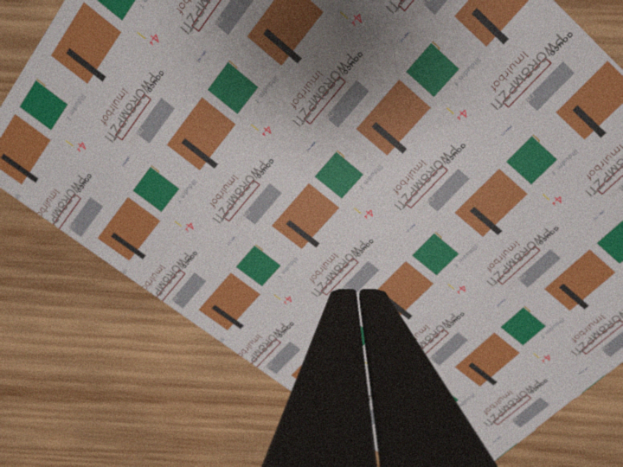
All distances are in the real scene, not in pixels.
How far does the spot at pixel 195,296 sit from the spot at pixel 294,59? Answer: Approx. 12.1 centimetres.
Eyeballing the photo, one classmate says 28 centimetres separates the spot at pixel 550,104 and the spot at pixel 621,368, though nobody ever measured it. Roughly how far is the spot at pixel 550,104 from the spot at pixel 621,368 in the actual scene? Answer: Approx. 13.9 centimetres.
